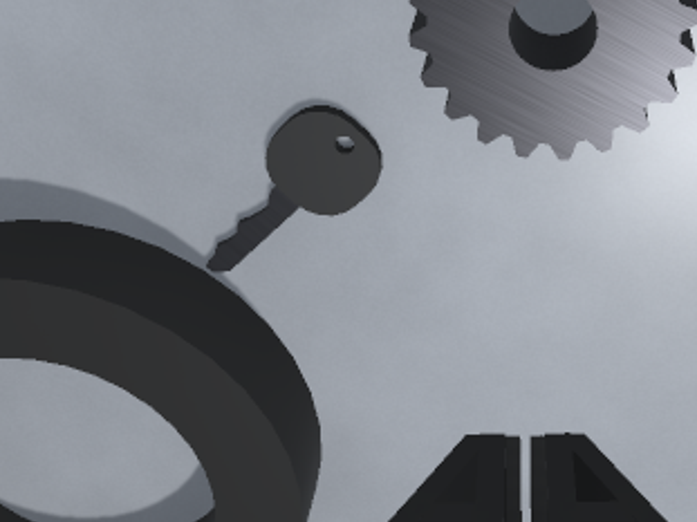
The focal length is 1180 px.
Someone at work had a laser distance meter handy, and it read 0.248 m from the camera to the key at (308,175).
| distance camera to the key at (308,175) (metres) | 0.248 |
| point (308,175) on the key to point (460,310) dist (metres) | 0.046 |
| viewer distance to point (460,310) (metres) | 0.263 |
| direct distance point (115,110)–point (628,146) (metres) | 0.106 |
